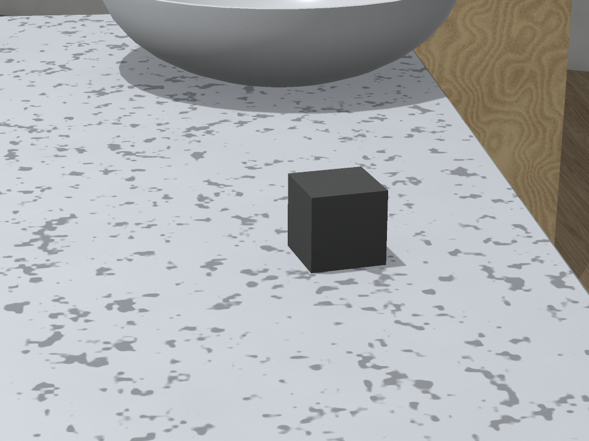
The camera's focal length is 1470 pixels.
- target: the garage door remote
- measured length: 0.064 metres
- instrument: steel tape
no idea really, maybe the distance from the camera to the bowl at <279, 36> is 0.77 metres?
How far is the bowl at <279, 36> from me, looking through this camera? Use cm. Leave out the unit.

68.3

